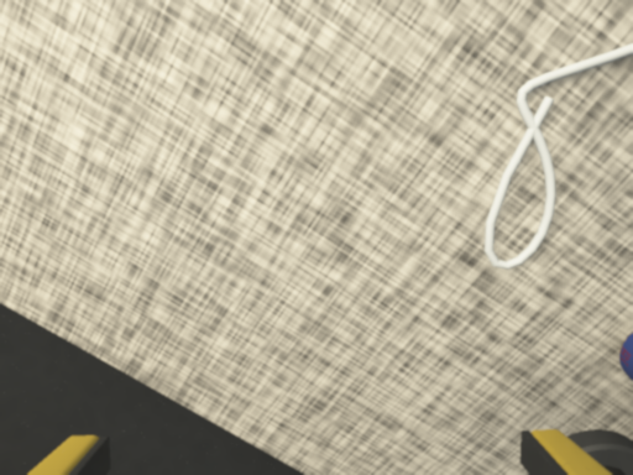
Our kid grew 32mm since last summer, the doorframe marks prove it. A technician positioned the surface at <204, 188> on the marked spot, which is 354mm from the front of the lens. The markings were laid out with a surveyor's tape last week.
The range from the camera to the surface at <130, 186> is 359mm.
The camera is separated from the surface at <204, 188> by 354mm.
